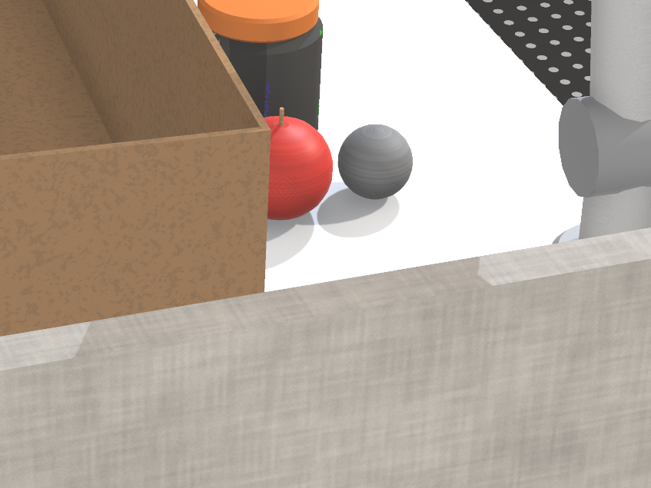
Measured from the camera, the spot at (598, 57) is 1.39 m away.
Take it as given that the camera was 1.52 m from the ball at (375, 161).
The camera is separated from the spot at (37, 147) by 1.57 m.
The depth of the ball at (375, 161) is 1.52 m.
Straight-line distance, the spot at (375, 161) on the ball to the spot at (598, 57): 0.18 m.
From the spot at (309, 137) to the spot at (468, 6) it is 0.3 m.
